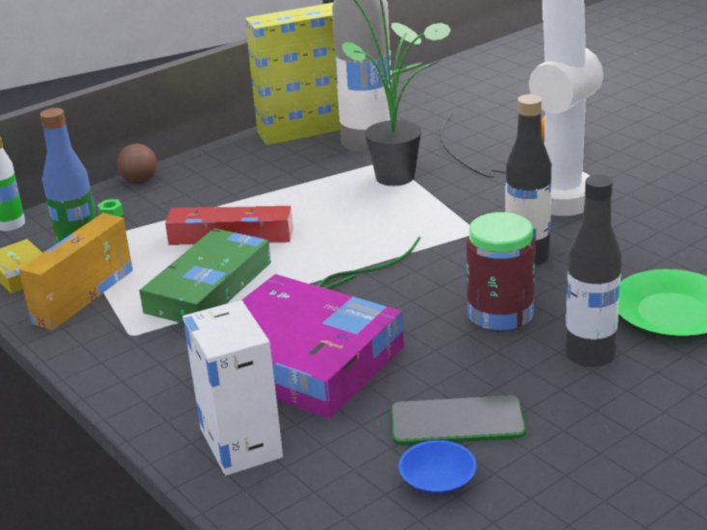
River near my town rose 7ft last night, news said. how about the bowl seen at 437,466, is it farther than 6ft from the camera no
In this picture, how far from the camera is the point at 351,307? 4.8ft
